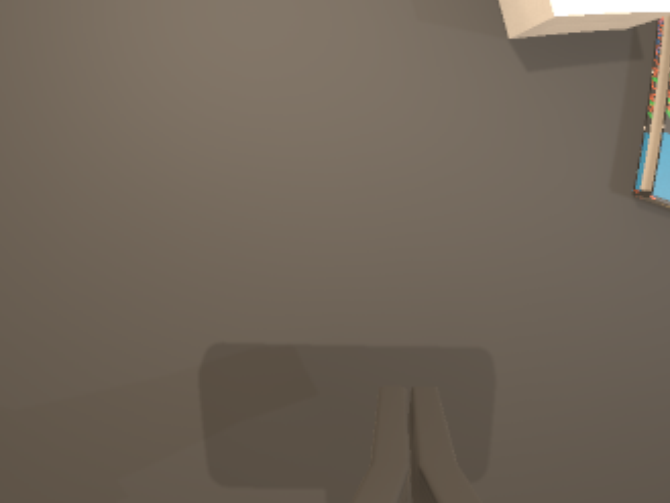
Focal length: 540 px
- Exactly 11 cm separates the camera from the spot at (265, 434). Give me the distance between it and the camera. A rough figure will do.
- That's given as 11 cm.
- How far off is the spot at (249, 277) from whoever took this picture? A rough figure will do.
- The depth is 10 cm.
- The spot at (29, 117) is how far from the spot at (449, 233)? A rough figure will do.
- It comes to 9 cm.
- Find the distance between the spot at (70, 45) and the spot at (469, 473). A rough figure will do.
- Straight line: 13 cm.
